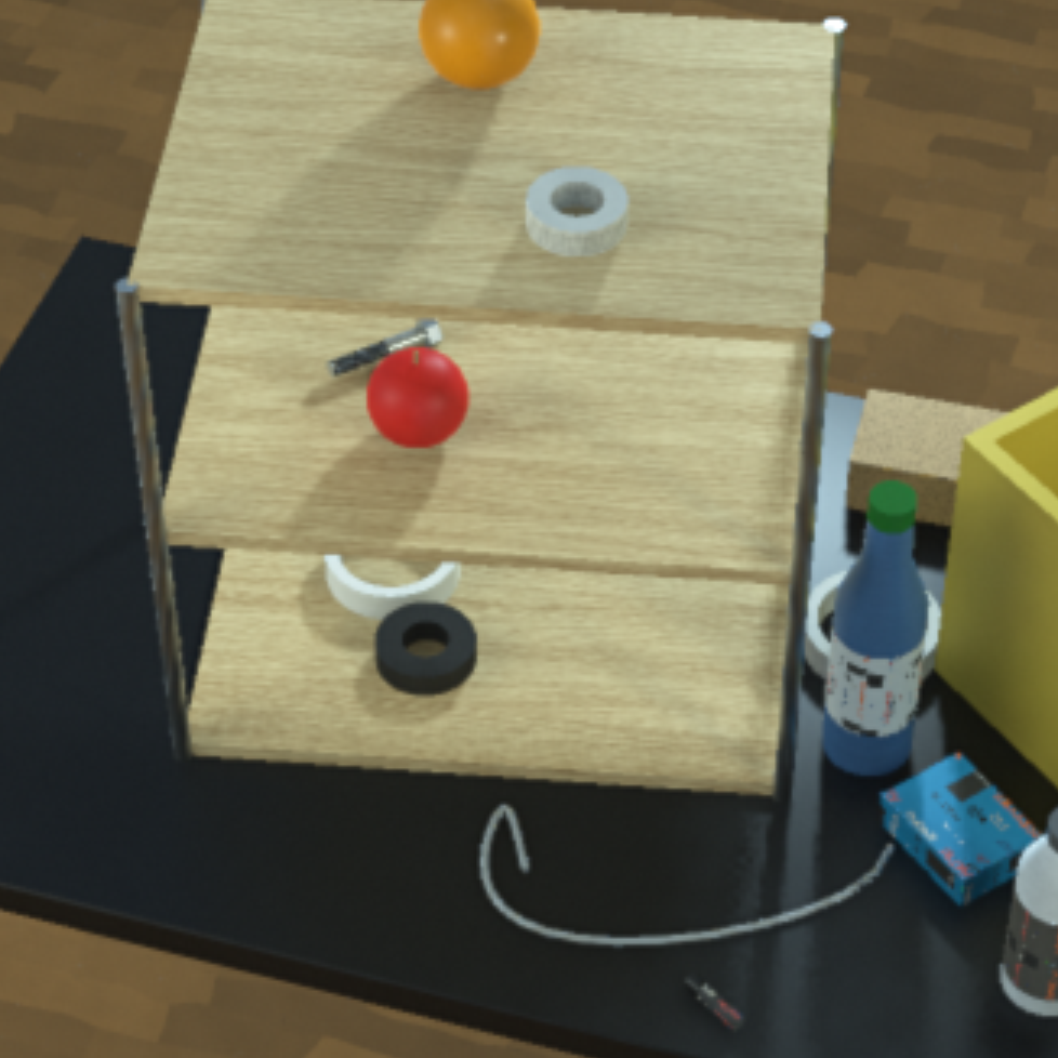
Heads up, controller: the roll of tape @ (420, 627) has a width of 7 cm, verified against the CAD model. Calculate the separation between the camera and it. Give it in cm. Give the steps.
Physical size = 7.0 cm (given)
Edge pixels: (378, 649), (475, 649)
Size in pixels = 475 − 378 = 97 px
Focal length ≈ 3230 px
Depth = focal length × physical size ÷ size in pixels = 3230 × 7.0 ÷ 97 = 233.1 cm
